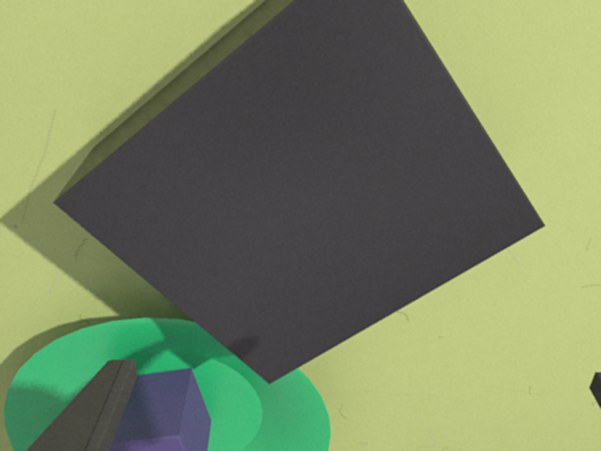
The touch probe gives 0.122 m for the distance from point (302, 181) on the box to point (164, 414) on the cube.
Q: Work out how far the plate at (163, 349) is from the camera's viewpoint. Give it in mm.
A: 227 millimeters
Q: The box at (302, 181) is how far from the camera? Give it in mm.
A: 149 millimeters
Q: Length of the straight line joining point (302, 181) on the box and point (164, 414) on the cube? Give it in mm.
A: 122 millimeters
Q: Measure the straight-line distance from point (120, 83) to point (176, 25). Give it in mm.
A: 26 millimeters
